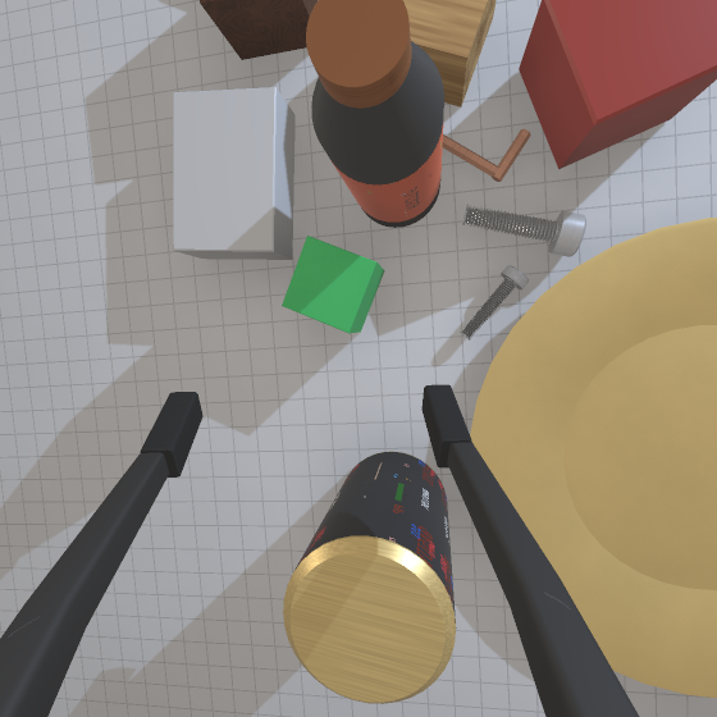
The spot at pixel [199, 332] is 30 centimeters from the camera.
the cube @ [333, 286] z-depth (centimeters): 24.2
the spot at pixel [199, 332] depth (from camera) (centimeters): 30
